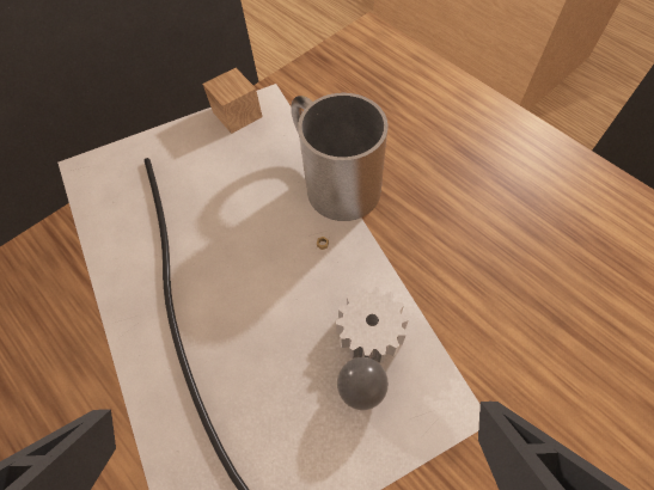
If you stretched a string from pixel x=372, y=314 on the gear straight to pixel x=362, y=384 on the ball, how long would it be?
It comes to 0.057 m.
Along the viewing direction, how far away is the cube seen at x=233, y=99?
Approximately 0.43 m.
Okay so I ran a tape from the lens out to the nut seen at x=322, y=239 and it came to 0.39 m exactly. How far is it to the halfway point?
That comes to 0.195 m.
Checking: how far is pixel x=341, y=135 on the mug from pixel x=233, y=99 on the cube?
It comes to 0.111 m.
